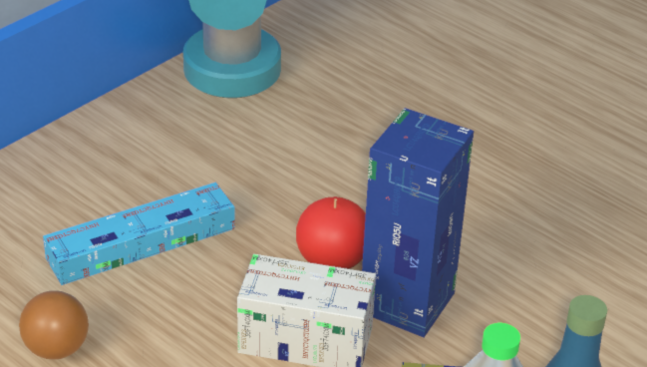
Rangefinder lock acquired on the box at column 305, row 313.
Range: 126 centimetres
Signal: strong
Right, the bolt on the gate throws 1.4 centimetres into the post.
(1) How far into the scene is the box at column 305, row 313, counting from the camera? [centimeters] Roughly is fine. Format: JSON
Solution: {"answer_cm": 126}
